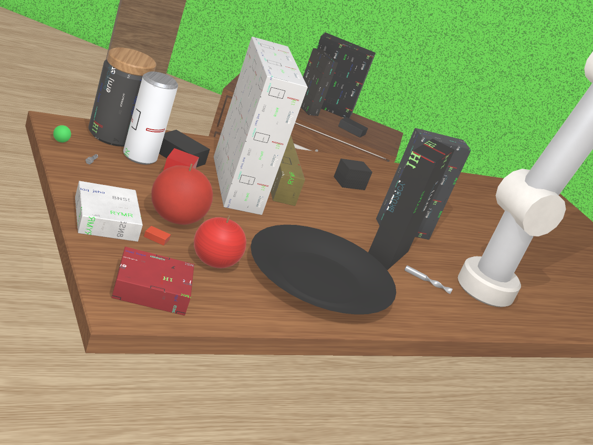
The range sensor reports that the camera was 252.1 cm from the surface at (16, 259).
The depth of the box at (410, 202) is 122.1 cm.
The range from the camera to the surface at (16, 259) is 252.1 cm.
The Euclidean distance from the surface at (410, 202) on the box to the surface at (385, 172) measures 38.8 cm.
